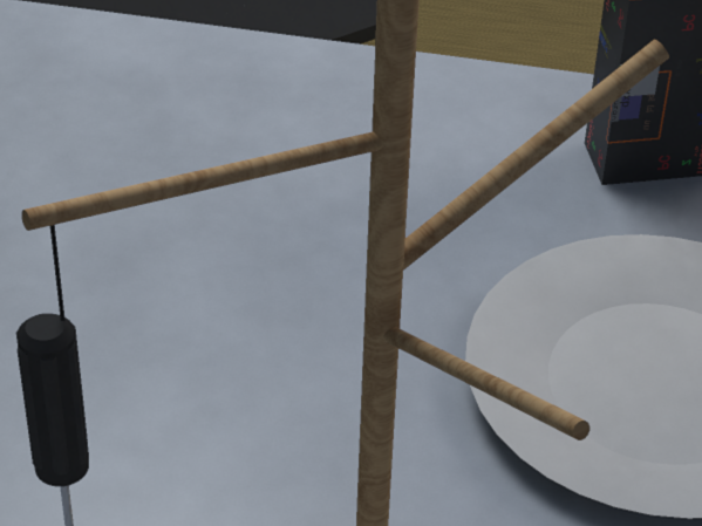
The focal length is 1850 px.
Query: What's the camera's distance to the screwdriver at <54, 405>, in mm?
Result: 589
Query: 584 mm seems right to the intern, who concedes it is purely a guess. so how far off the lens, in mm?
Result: 589
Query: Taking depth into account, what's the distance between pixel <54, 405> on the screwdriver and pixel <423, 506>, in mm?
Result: 345
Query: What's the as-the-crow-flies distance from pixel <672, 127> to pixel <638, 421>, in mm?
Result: 205
